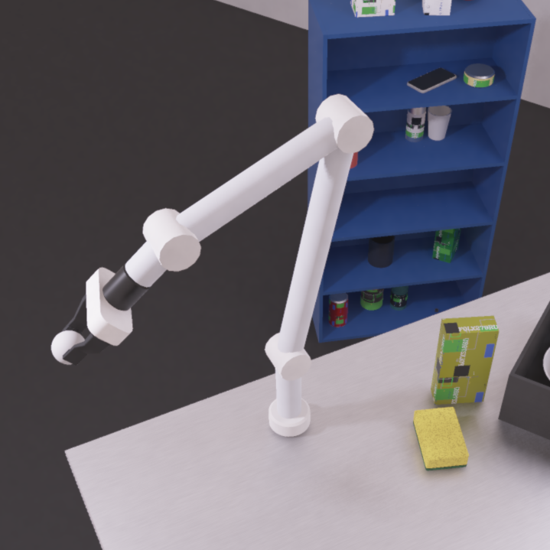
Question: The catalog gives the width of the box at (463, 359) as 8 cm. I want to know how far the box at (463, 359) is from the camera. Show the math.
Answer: Real size ~ 8.0 cm (from the question)
Endpoints: (436, 356), (491, 364)
Size in the image = sqrt((491 - 436)**2 + (364 - 356)**2) = 56 px
Focal length ~ 860 px
Distance = focal length * real size / size in the image = 860 * 8.0 / 56 = 122.9 cm
